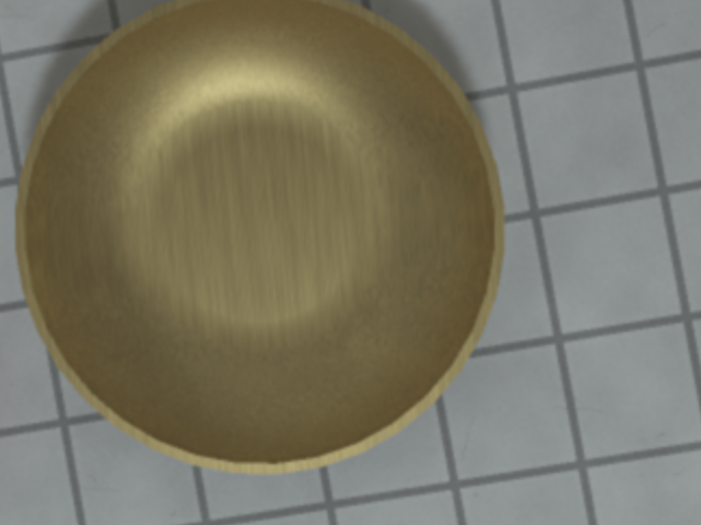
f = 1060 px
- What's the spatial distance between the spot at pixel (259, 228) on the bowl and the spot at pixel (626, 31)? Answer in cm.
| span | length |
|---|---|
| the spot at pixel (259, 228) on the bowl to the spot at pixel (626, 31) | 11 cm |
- 11 cm
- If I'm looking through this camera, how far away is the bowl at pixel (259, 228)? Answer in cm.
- About 28.3 cm
